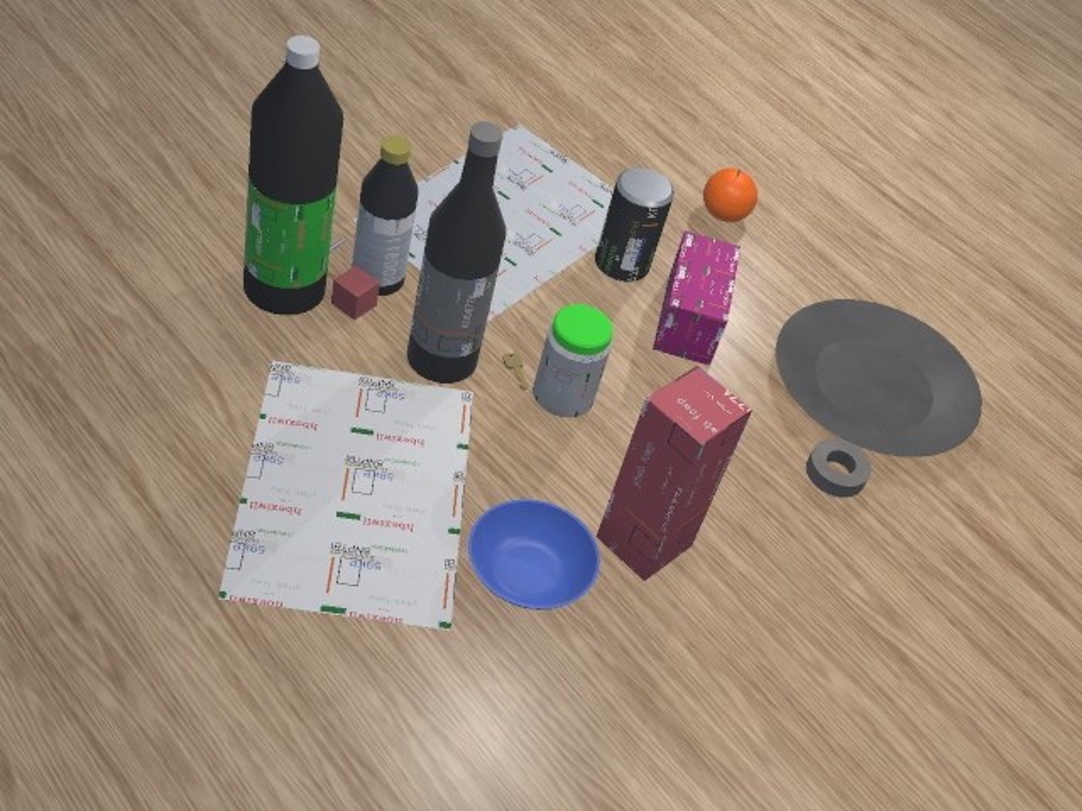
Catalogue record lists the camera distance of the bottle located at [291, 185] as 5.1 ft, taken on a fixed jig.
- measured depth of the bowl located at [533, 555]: 5 ft
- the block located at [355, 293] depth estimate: 5.5 ft
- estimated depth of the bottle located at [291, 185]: 5.1 ft
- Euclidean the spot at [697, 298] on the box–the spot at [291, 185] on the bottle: 1.7 ft
